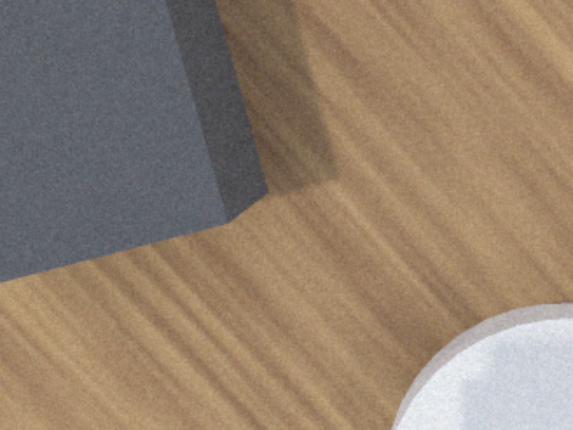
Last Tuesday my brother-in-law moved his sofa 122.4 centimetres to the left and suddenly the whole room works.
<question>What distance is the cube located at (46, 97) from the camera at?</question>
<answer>Around 18.2 centimetres.</answer>
